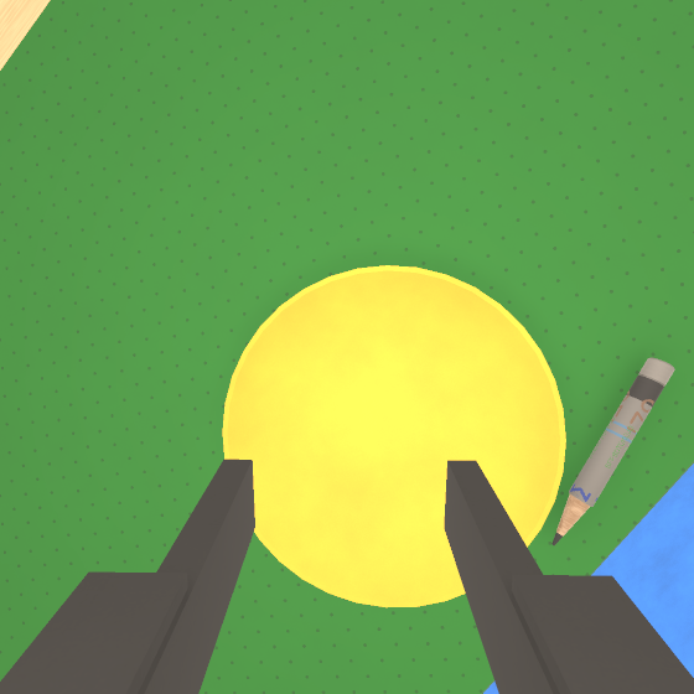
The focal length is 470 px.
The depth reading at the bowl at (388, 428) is 294 millimeters.
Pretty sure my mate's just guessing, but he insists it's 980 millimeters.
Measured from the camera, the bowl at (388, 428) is 294 millimeters away.
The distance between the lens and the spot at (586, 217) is 284 millimeters.
